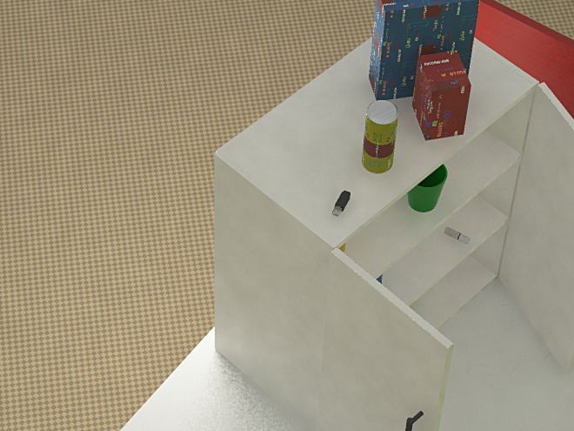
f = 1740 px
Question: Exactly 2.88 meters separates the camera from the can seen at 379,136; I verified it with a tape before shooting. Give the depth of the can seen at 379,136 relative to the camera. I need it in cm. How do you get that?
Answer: Distance from the camera ~ 288.0 cm, as given
No estimate is needed, so the answer is 288.0 cm.
